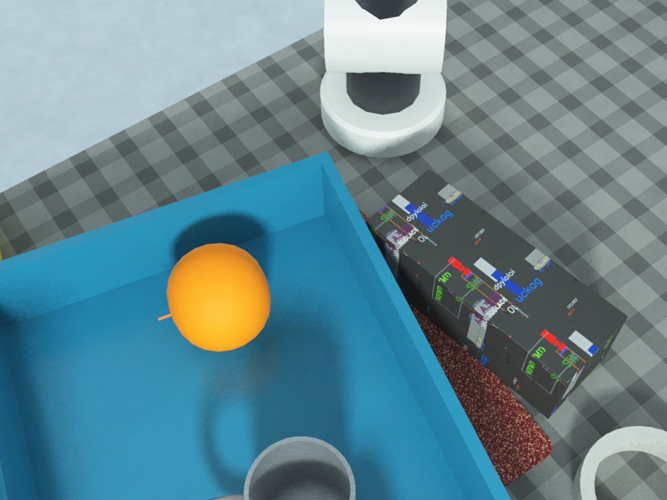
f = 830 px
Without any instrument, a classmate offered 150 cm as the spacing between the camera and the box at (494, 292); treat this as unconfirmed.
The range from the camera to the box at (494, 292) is 60 cm.
